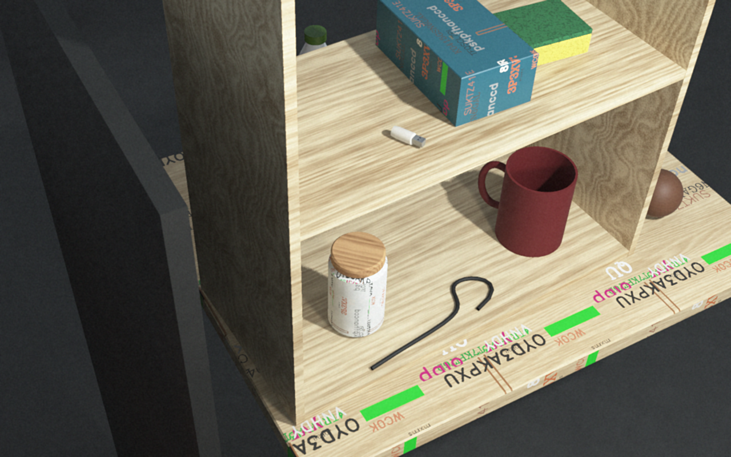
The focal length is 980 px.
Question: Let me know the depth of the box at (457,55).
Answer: 98.1 cm

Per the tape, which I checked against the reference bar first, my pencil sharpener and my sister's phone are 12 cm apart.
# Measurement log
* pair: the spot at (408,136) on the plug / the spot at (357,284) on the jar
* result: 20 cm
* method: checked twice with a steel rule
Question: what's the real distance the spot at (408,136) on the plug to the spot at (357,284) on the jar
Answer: 20 cm

